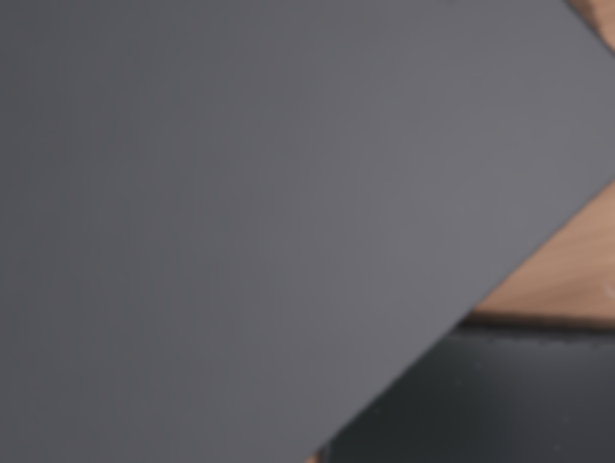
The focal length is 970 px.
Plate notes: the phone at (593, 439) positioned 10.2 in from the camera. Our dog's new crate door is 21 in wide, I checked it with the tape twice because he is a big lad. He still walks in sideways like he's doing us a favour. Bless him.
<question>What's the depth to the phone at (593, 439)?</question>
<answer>10.2 in</answer>
